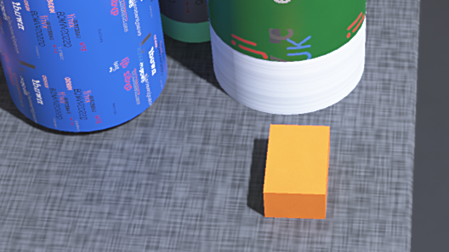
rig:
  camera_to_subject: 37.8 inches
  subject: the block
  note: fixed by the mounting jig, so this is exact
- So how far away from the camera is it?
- 37.8 inches
